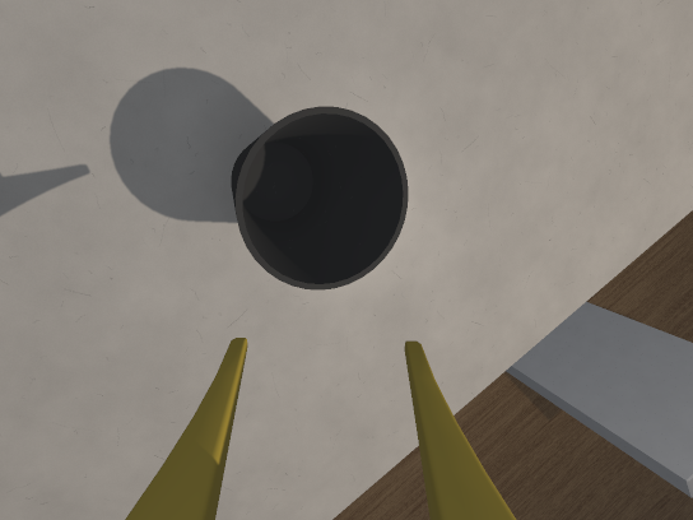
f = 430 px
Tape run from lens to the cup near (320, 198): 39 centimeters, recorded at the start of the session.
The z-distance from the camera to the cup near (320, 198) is 39 centimeters.
